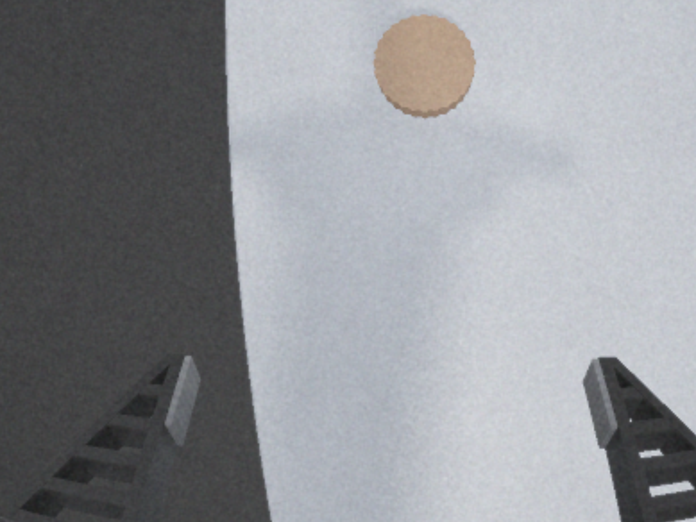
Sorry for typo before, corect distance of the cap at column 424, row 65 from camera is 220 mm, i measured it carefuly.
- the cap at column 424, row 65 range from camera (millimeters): 220
